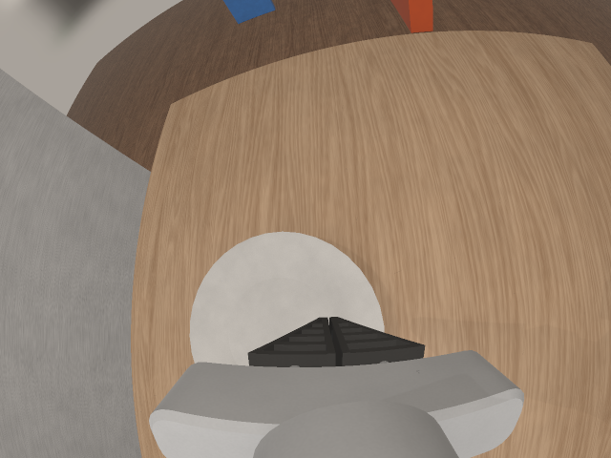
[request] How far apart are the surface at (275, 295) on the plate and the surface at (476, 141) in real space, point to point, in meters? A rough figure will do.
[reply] About 0.28 m.
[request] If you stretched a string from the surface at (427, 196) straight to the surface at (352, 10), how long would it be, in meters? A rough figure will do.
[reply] About 1.93 m.
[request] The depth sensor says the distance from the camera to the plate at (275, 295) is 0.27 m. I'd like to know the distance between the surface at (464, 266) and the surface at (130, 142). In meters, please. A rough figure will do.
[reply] About 2.28 m.
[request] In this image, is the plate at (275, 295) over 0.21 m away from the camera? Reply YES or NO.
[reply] YES.
